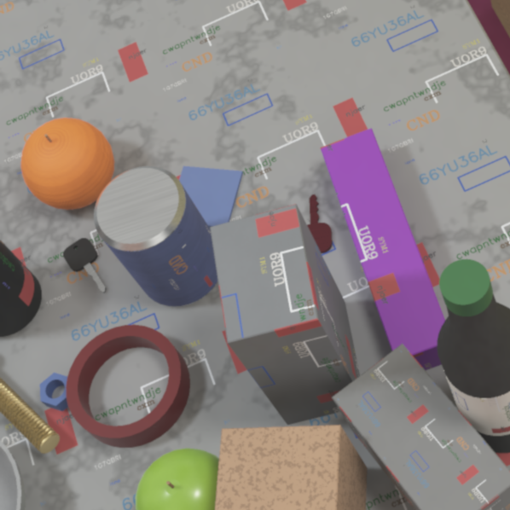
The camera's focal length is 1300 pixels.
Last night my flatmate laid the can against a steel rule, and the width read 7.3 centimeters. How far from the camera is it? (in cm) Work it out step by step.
Real size = 7.3 cm (given)
Edges: (123, 266), (196, 207)
Apparent size = sqrt((196 - 123)^2 + (266 - 207)^2) = 94 px
Distance = focal length * real size / apparent size = 1300 * 7.3 / 94 = 101.0 cm
